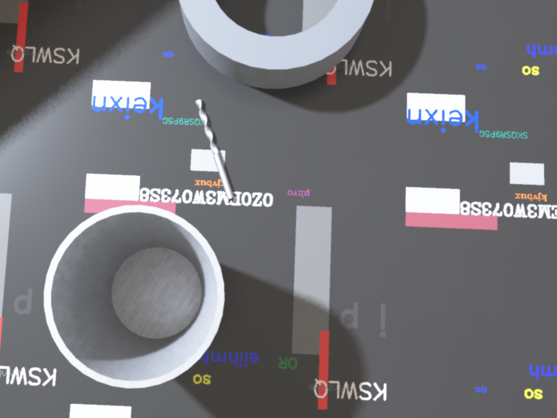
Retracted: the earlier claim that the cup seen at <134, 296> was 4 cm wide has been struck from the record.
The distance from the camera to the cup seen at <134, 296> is 49.8 cm.
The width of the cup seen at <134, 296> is 8.2 cm.
